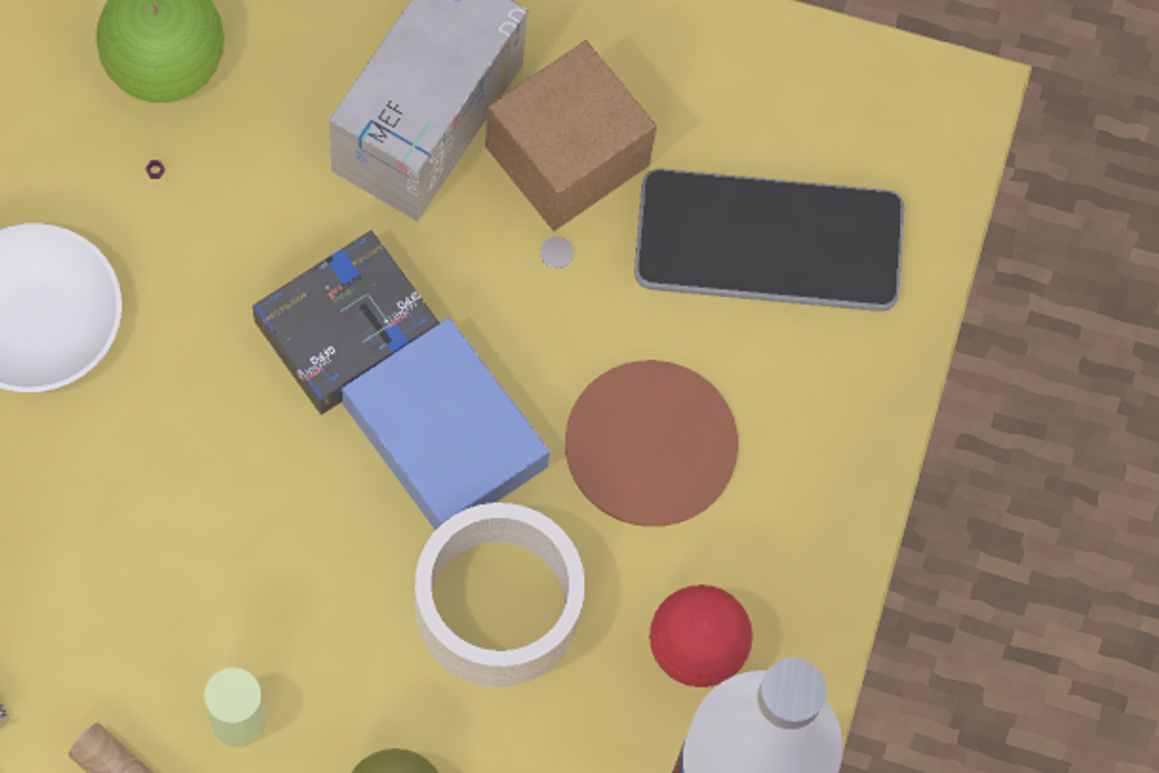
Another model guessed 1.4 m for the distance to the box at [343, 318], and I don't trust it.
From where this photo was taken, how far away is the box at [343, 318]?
1.77 m.
